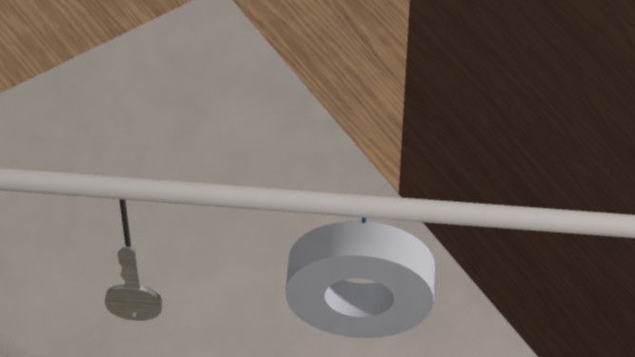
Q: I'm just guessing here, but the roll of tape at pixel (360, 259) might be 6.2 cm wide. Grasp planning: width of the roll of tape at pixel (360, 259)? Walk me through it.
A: Depth ~ 92.3 cm
Edges: (287, 276), (433, 282)
Size in pixels = sqrt((433 - 287)**2 + (282 - 276)**2) = 146 px
Focal length ~ 2030 px
Real size = depth * size in pixels / focal length = 92.3 * 146 / 2030 = 6.6 cm
